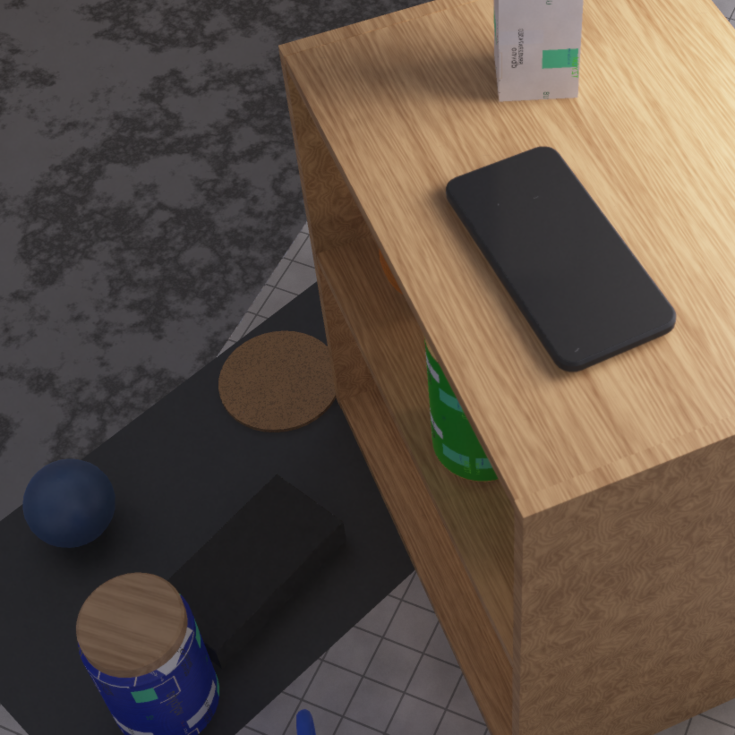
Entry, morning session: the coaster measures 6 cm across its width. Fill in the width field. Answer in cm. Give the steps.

Physical size = 6.0 cm, as given
No estimate is needed, so the answer is 6.0 cm.
